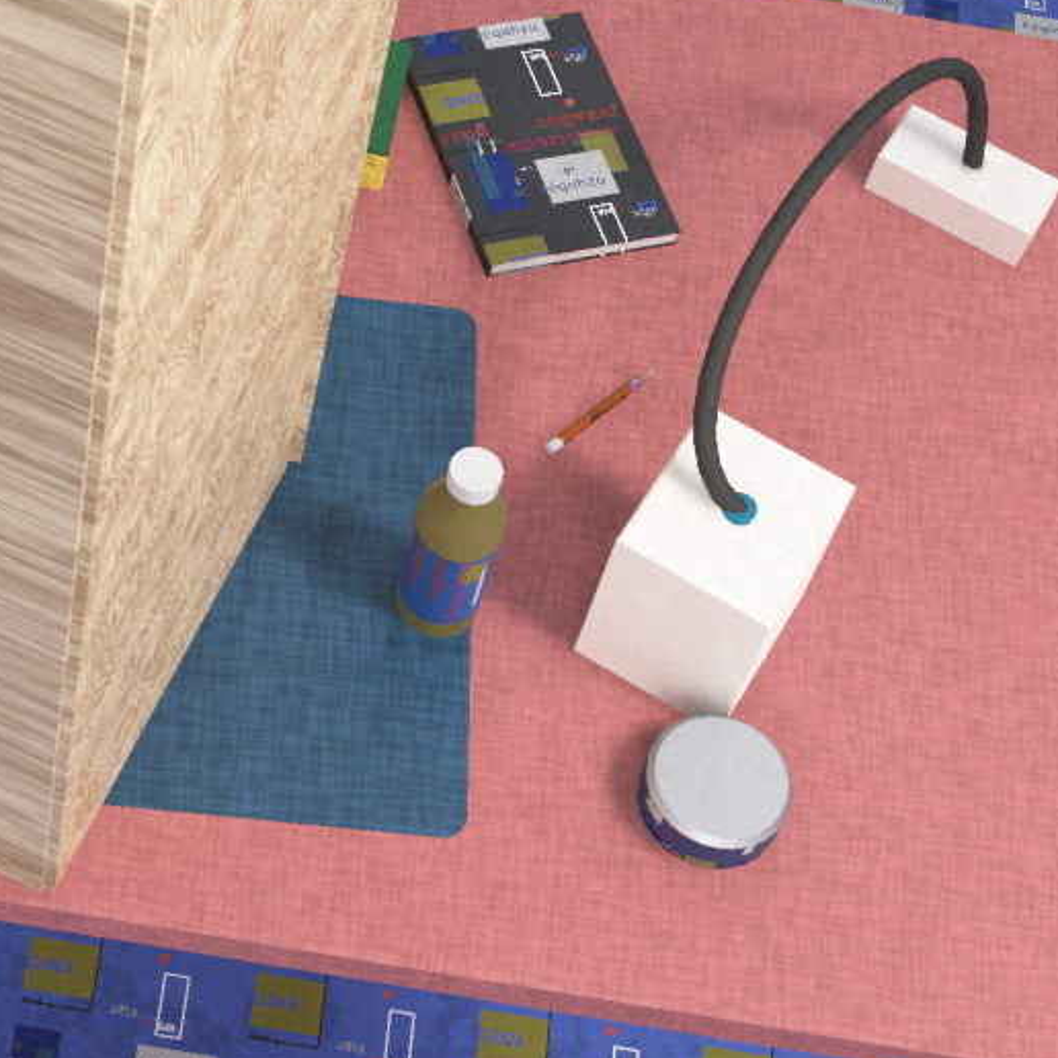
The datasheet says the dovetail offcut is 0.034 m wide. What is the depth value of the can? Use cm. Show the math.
Physical span ≈ 8.4 cm
Opposite edges: (646, 758), (782, 825)
Span in the image = √((782 − 646)² + (825 − 758)²) = 152 px
Focal length ≈ 2930 px
Distance = focal length × physical span / span in the image = 2930 × 8.4 / 152 = 161.9 cm
